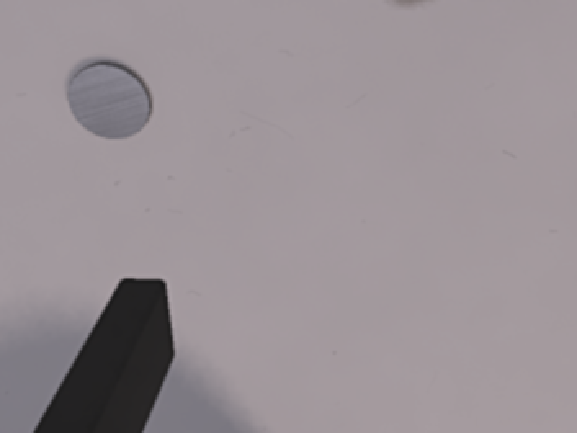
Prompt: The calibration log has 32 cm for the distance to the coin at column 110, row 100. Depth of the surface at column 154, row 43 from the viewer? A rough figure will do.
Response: 31 cm

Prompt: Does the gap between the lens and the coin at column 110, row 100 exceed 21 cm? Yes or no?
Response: Yes

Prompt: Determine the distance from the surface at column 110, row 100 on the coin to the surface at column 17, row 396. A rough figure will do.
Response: 15 cm

